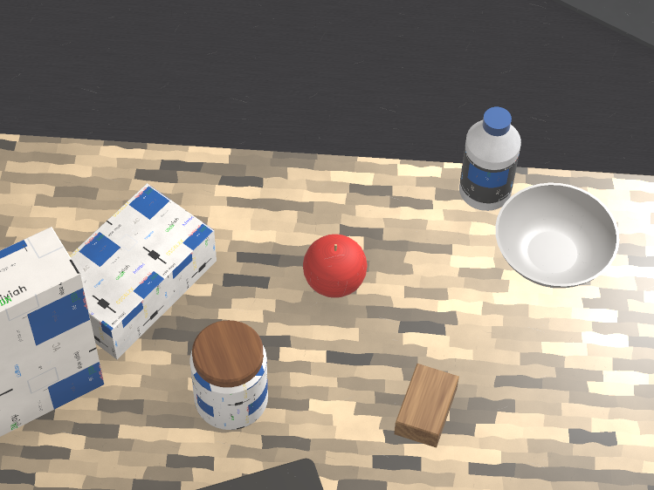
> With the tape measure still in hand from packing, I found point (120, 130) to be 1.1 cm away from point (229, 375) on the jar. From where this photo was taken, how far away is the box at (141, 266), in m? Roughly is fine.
Roughly 1.7 m from the viewpoint.
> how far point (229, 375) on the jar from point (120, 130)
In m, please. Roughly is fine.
Roughly 1.1 m. The 1.1 cm figure must have the wrong number or unit.
